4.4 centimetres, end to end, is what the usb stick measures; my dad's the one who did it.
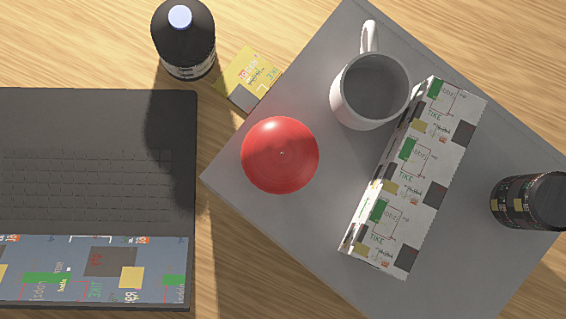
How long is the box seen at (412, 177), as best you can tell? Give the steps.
Distance ≈ 90.4 cm
Edge pixels: (371, 266), (455, 86)
Size in pixels = √((455 − 371)² + (266 − 86)²) = 199 px
Focal length ≈ 980 px
True size = distance × size in pixels ÷ focal length = 90.4 × 199 ÷ 980 = 18.4 cm
